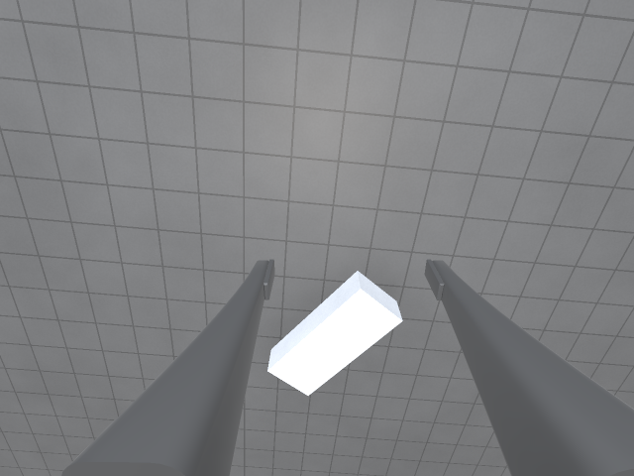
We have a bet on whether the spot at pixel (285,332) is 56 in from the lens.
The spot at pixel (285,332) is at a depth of 8 in.
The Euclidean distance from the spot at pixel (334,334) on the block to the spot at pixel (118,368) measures 5 in.
